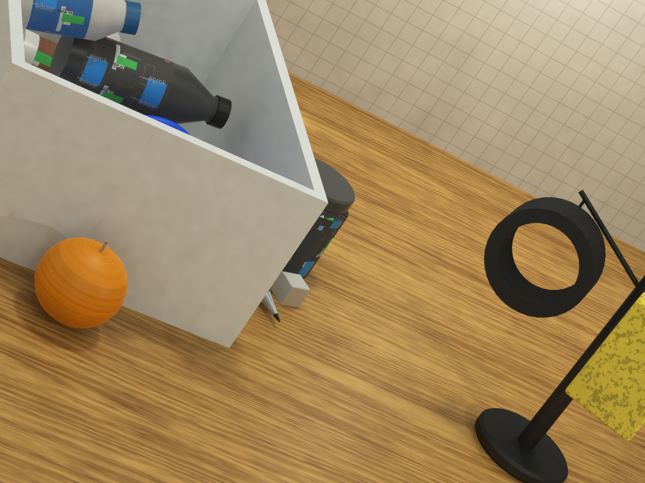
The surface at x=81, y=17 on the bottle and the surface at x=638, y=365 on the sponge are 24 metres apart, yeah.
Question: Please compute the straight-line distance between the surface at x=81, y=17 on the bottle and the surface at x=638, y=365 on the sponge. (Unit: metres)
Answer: I think there's been a mix-up: it looks like 0.58 metres, not 24 metres.

